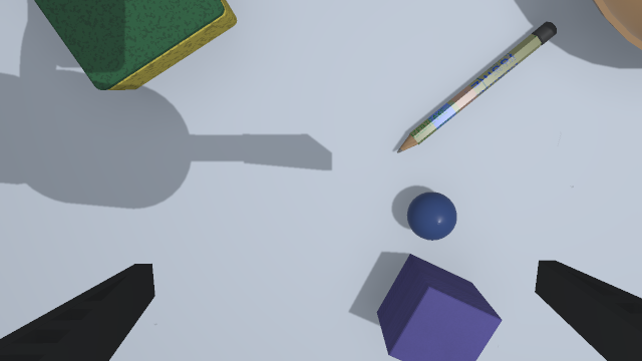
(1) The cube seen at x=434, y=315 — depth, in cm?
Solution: The range from the camera to the cube seen at x=434, y=315 is 21.6 cm.
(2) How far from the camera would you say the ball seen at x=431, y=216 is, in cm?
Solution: The ball seen at x=431, y=216 sits 22.3 cm from the camera.
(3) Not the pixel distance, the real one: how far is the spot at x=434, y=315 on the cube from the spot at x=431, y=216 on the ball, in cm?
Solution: The segment joining the spot at x=434, y=315 on the cube and the spot at x=431, y=216 on the ball has a length of 5.2 cm.
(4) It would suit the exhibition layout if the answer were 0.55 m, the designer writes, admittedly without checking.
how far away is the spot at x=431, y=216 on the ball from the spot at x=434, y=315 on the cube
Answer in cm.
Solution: From the spot at x=434, y=315 on the cube to the spot at x=431, y=216 on the ball it is 5.2 cm.
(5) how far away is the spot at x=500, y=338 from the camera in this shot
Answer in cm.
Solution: Seen from the camera, the spot at x=500, y=338 lies at a depth of 27 cm.
